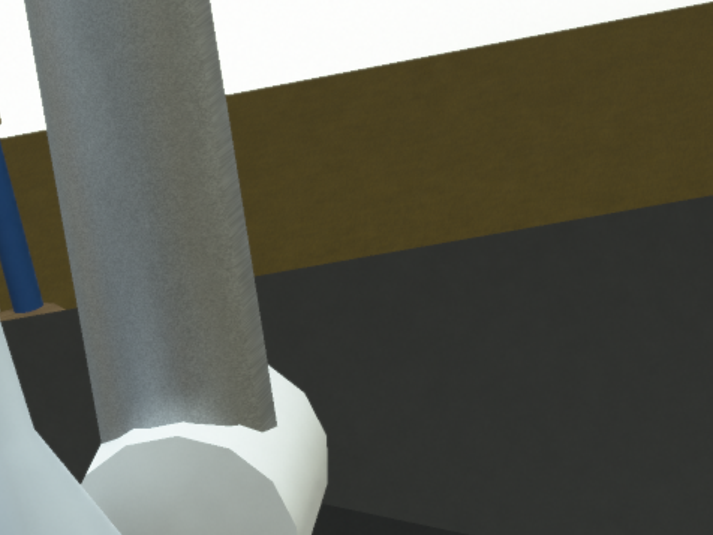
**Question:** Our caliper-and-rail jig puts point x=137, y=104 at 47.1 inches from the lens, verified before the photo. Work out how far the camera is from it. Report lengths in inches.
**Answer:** 47.1

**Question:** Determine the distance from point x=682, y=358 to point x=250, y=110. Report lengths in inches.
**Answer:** 150

